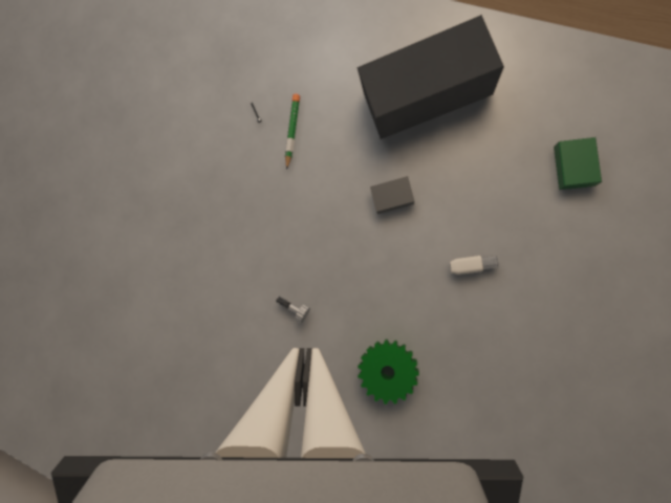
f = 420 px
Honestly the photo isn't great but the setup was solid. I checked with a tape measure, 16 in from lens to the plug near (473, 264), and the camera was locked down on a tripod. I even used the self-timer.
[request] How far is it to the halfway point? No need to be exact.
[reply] 8 in
